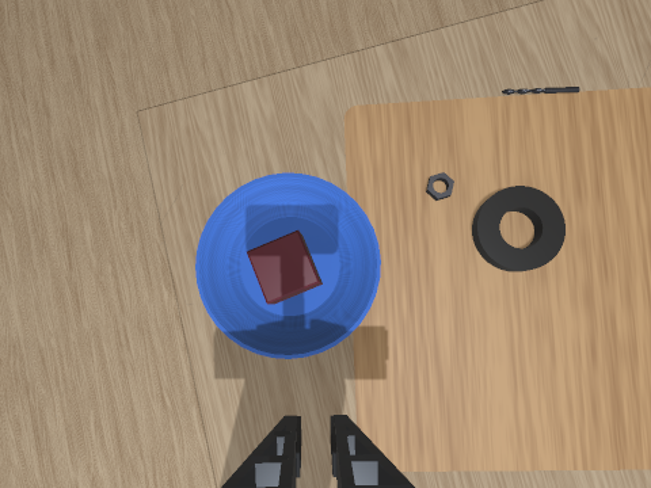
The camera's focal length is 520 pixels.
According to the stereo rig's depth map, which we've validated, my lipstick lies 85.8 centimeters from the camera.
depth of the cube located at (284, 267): 38.5 centimeters
